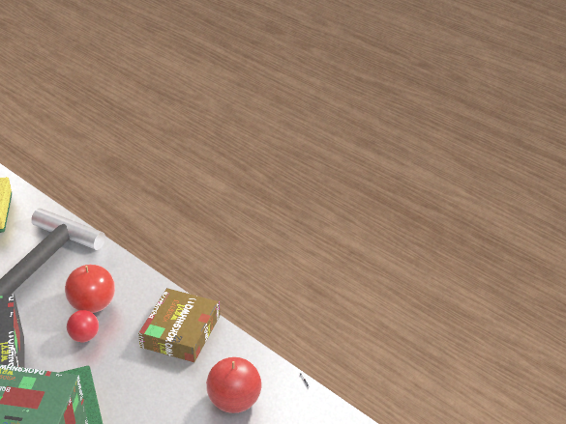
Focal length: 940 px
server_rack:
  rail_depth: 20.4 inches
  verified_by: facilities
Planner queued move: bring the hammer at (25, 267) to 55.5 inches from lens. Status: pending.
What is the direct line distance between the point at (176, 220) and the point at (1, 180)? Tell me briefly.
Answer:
Roughly 42.7 inches in a straight line.
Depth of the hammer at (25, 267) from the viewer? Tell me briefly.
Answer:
49.2 inches.
